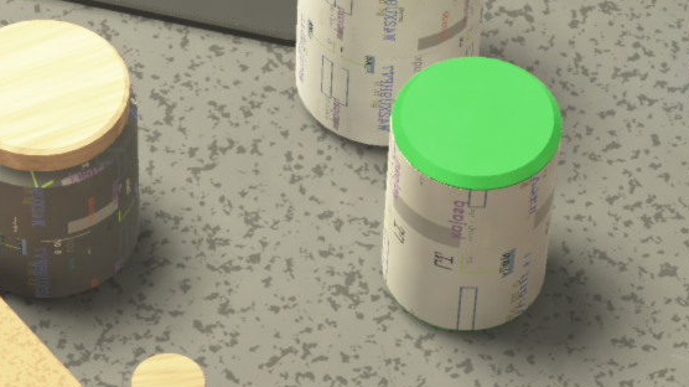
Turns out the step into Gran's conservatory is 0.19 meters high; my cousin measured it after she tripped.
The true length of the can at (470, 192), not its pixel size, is 0.13 meters.
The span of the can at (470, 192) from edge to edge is 0.07 meters.
